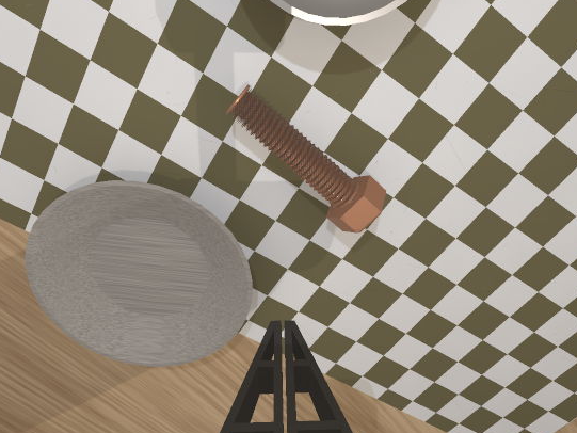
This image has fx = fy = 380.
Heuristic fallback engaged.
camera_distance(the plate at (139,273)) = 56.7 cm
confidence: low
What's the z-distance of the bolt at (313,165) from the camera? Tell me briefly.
I'd estimate 21 cm.
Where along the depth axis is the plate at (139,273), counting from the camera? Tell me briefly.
26.1 cm, roughly.
